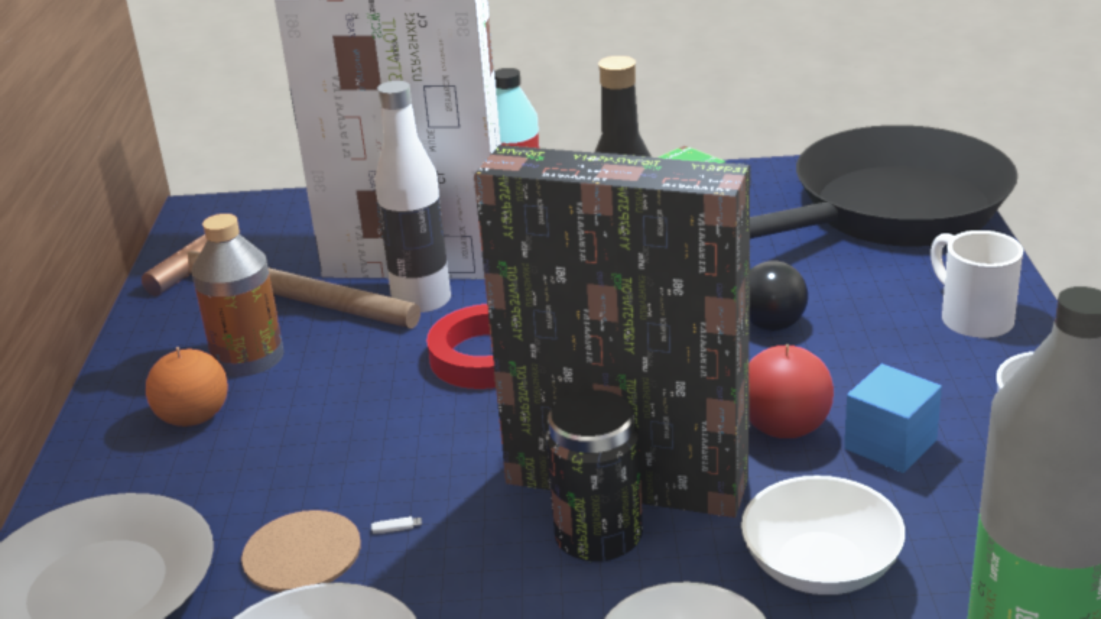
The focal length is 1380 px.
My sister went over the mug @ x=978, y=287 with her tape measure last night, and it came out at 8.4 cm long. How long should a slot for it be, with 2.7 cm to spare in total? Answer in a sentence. That would be 11.1 cm.
